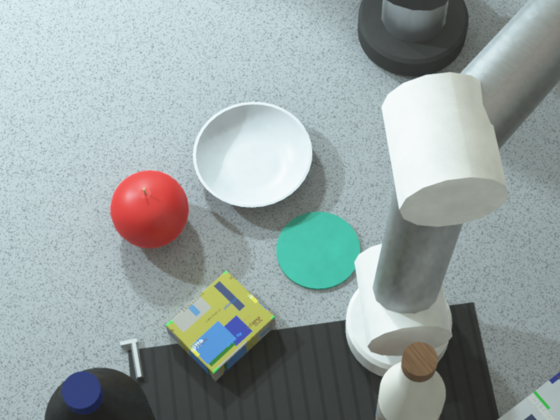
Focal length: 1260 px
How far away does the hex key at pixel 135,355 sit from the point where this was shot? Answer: 1306 millimetres
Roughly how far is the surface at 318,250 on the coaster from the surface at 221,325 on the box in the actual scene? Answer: 139 millimetres
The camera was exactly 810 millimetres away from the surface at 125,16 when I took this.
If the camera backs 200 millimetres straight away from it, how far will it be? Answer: 1010 millimetres
